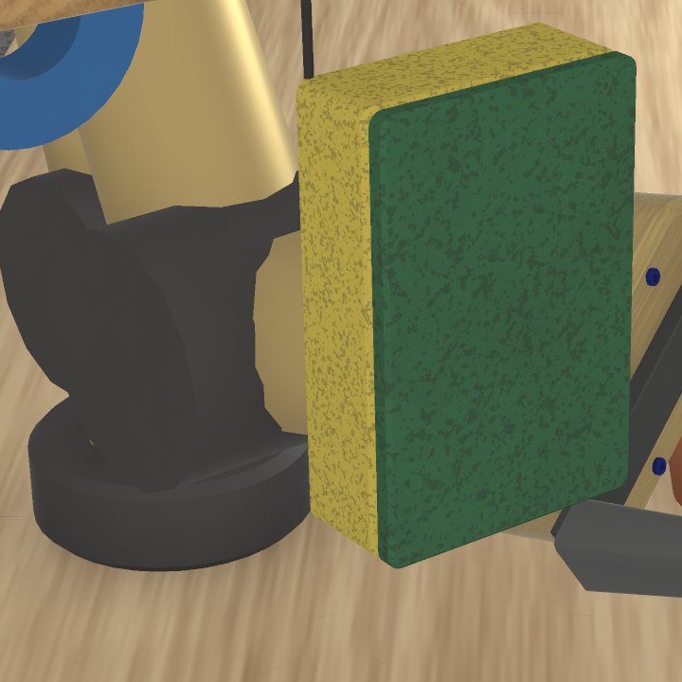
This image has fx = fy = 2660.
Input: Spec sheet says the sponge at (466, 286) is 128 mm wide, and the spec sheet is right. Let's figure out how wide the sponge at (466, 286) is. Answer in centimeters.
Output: It's 12.8 cm.
